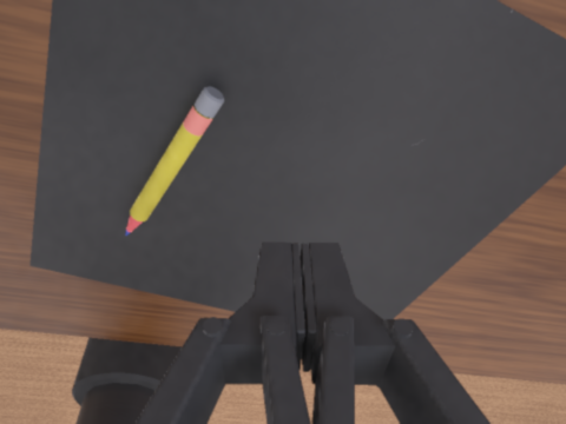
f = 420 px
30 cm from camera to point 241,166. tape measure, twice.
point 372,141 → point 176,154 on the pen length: 13 cm
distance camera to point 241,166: 30 cm
